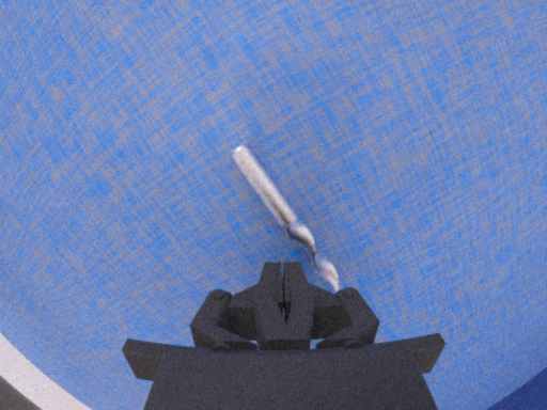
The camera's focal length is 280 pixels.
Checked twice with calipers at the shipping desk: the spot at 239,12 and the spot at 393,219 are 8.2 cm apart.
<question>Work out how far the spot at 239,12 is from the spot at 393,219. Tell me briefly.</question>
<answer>Measured point to point, the spot at 239,12 and the spot at 393,219 are 8.2 cm apart.</answer>
